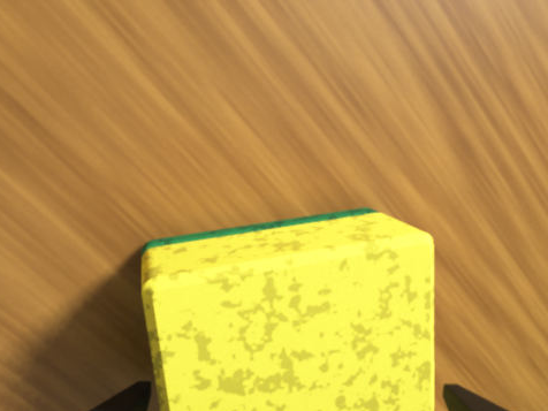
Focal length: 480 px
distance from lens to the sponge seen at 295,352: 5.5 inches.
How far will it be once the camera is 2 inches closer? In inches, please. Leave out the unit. 3.5
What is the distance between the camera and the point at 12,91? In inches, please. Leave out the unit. 5.7
